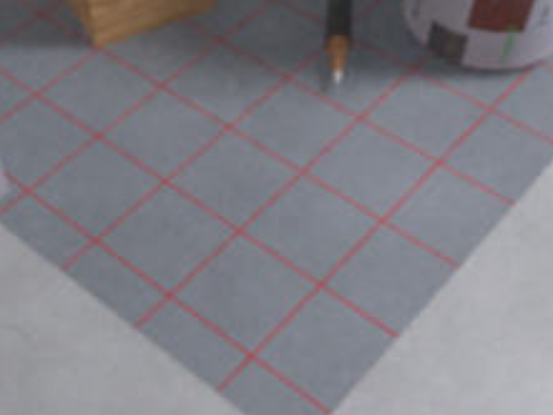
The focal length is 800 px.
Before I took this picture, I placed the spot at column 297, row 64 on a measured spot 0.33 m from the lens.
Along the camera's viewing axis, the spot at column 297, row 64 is 0.33 m out.
